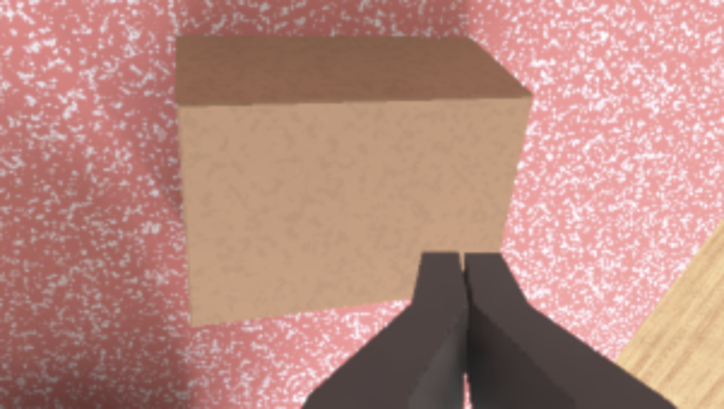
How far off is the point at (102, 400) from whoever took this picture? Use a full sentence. The camera sees the point at (102, 400) at a depth of 27.9 cm.
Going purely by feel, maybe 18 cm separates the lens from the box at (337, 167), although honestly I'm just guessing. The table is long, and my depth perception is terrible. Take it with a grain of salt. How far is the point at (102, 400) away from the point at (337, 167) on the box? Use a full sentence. Between the point at (337, 167) on the box and the point at (102, 400), the distance is 16 cm.
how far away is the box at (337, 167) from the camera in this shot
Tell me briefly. The box at (337, 167) sits 18.4 cm from the camera.
